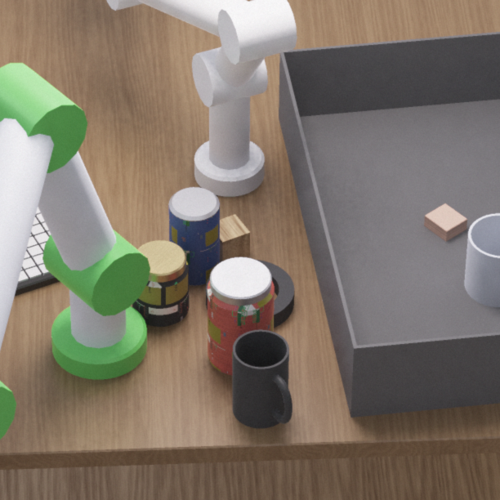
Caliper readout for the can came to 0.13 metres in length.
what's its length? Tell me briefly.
Using the given value, 0.13 metres.
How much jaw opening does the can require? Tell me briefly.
0.06 metres wide.
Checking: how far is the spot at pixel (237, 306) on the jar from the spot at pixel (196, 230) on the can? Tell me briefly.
0.17 metres
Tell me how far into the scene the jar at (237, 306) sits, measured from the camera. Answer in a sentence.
The depth is 3.47 metres.
